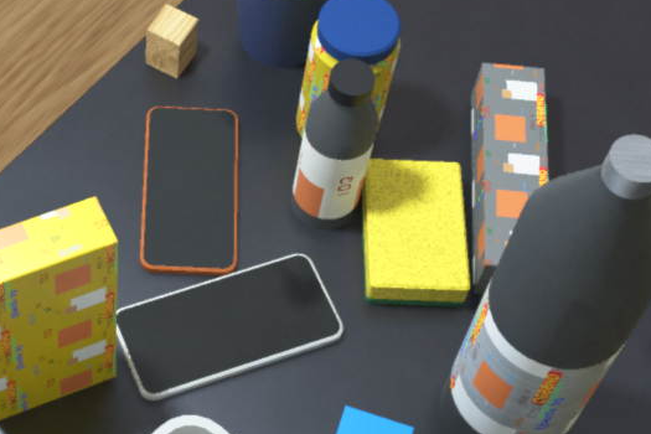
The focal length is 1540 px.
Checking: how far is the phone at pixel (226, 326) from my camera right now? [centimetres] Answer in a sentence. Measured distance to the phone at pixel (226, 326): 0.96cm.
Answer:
About 109cm, going by the photo. Is 0.96cm a typo?
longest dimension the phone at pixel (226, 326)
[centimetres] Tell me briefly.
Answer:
Somewhere around 15.3cm.
